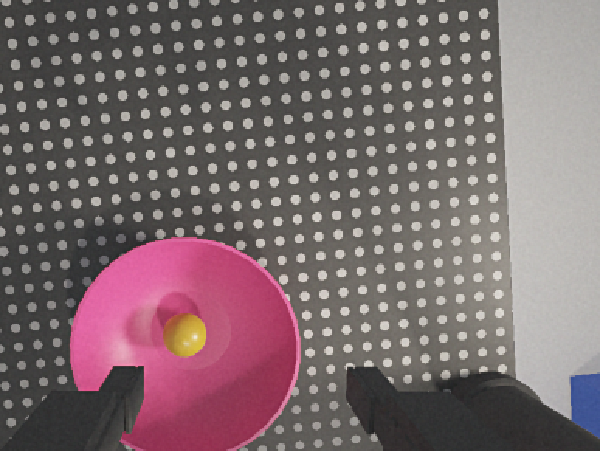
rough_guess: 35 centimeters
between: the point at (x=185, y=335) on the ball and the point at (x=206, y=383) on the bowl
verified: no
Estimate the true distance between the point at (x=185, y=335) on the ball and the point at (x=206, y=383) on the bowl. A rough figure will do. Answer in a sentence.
Taking depth into account, the point at (x=185, y=335) on the ball and the point at (x=206, y=383) on the bowl are 7 centimeters apart.
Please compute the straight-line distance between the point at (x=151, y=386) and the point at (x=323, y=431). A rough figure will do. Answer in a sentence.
Going straight from the point at (x=151, y=386) to the point at (x=323, y=431) covers 18 centimeters.
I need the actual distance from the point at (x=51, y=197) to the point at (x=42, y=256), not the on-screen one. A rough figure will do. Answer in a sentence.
The 3D distance between the point at (x=51, y=197) and the point at (x=42, y=256) comes to 6 centimeters.
